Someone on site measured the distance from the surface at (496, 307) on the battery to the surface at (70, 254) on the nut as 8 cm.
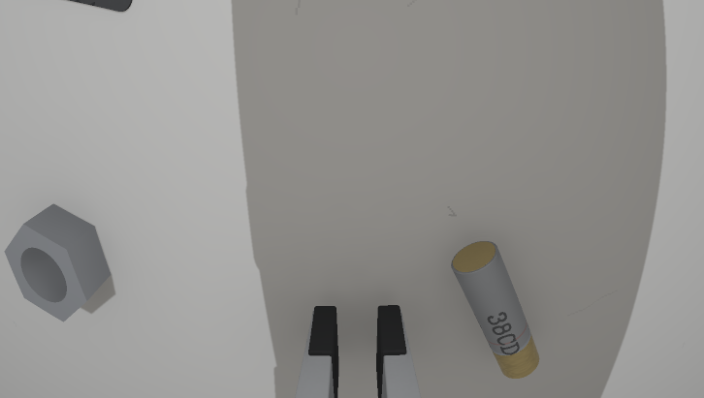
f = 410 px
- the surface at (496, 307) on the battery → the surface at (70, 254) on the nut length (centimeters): 8
